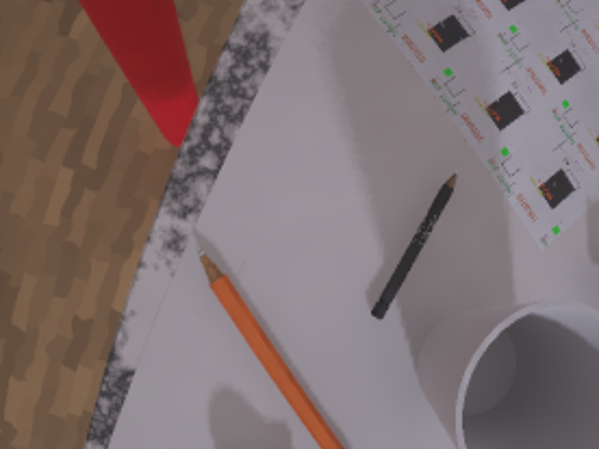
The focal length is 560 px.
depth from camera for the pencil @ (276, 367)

274 mm

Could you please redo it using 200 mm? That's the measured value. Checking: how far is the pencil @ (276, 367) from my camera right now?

200 mm

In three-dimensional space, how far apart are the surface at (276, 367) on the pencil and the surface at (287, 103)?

100 mm

